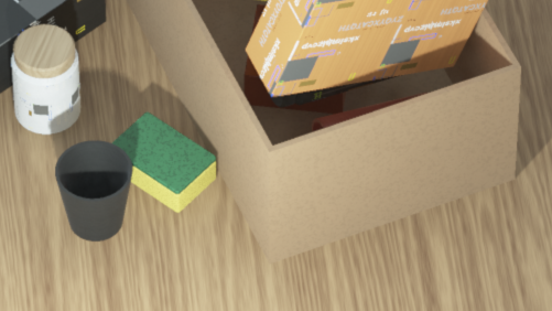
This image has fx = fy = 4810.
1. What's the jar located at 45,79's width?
0.06 m
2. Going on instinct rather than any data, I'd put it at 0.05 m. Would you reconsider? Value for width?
0.06 m
